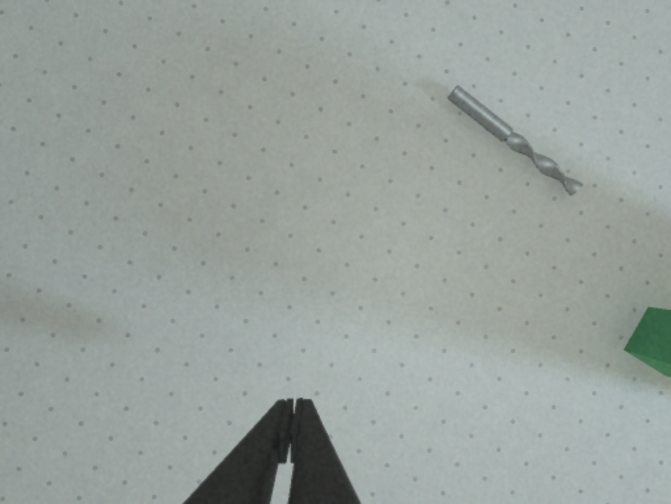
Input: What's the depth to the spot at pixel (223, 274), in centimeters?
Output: 14.8cm
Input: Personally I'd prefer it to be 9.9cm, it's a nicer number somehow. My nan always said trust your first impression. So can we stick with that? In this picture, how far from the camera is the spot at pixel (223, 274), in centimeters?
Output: 14.8cm
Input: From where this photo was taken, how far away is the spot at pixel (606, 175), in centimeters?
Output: 15.5cm
